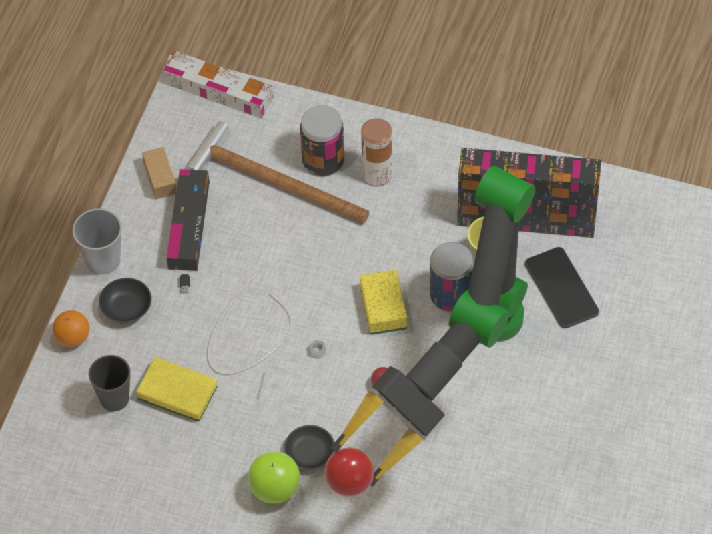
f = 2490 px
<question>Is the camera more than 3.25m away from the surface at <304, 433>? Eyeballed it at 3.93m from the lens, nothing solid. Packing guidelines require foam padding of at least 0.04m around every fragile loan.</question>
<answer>yes</answer>
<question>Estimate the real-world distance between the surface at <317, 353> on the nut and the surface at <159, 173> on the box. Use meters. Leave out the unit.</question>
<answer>0.45</answer>
